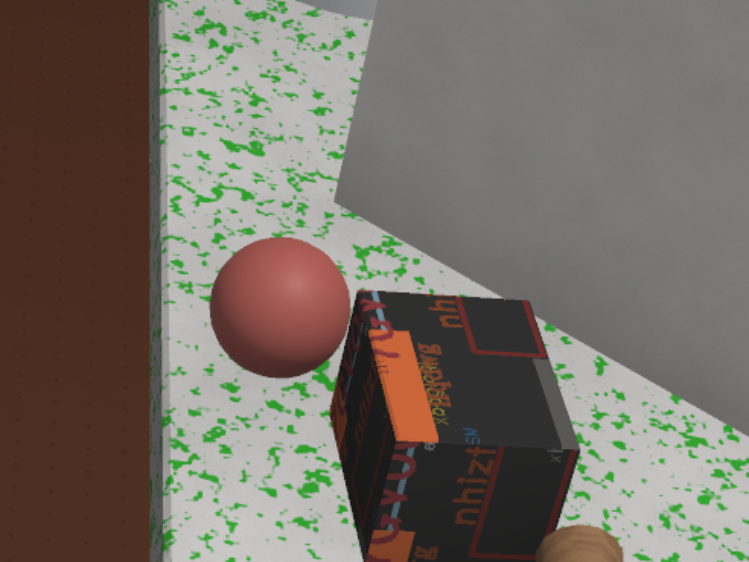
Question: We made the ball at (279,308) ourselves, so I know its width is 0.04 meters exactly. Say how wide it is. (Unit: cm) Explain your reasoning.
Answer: True span ≈ 4.0 cm (given)
So the width is 4.0 cm.
